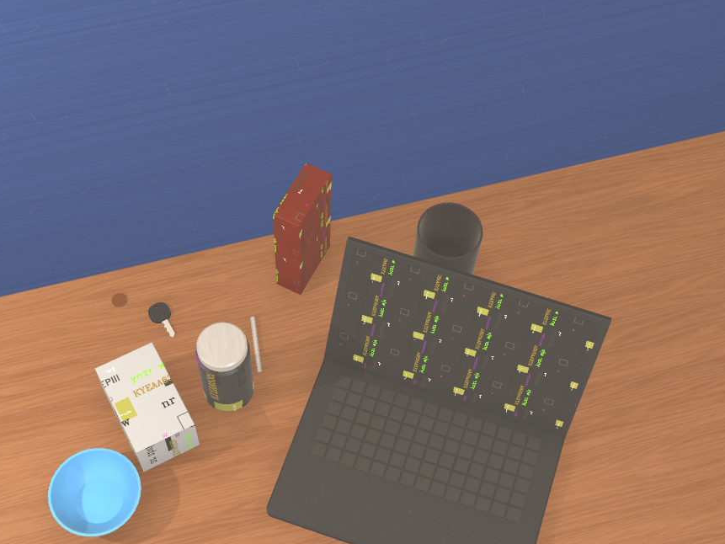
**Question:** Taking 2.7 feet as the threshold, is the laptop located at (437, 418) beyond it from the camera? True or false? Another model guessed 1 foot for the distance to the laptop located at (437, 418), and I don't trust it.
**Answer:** True.

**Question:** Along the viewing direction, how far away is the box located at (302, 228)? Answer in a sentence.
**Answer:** It's roughly 4.7 feet from the lens.

